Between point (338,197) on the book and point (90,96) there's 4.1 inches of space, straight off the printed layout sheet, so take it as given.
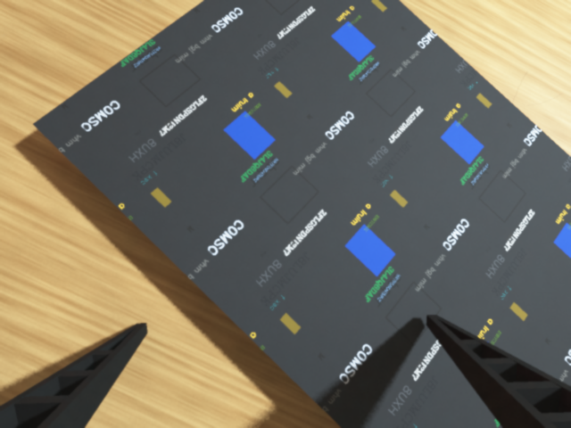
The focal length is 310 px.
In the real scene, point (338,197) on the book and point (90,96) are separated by 4.1 inches, point to point.
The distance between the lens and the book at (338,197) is 5 inches.
